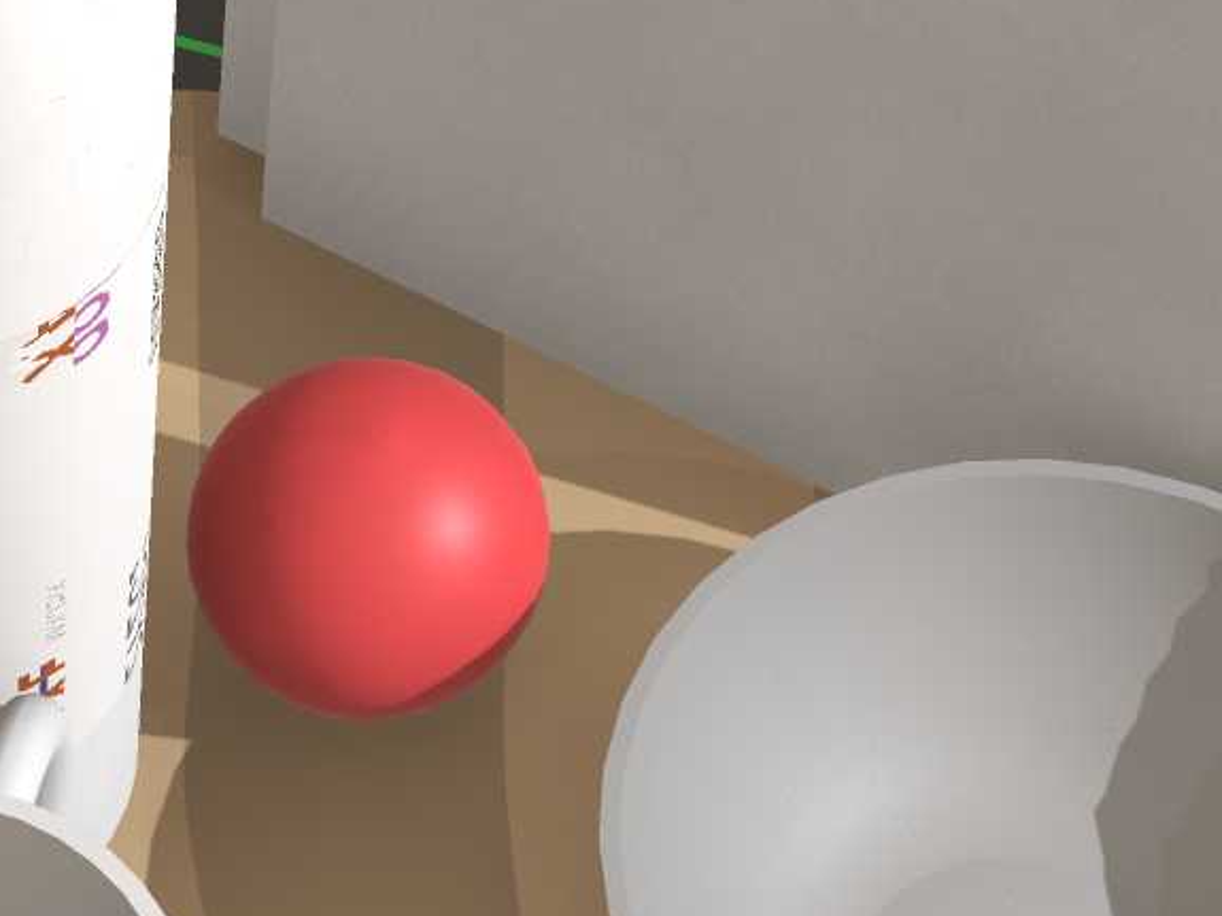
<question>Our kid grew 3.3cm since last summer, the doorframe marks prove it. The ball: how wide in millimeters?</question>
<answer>56</answer>
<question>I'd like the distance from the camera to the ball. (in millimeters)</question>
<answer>741</answer>
